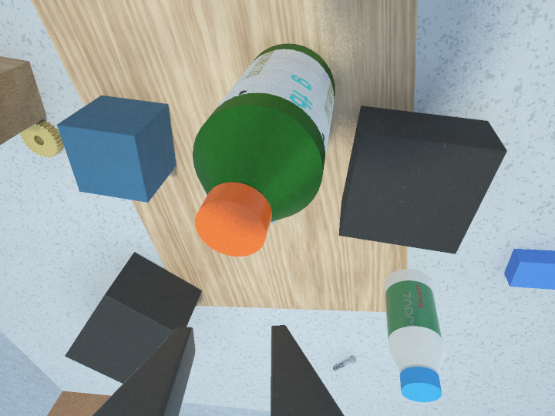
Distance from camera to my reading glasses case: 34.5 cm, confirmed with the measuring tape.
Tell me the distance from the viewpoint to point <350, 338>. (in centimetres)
I'd estimate 44.7 cm.

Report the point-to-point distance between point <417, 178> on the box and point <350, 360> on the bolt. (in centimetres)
roughly 30.3 cm

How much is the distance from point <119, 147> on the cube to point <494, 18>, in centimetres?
Around 25.7 cm.

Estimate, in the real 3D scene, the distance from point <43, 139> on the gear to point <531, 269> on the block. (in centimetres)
roughly 44.4 cm

